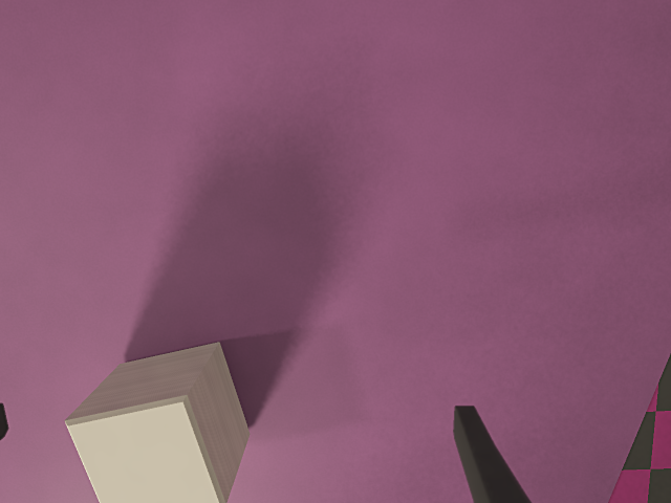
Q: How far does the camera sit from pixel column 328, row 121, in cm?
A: 17.9 cm.
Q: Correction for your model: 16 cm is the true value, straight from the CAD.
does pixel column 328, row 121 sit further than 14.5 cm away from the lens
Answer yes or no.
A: Yes.
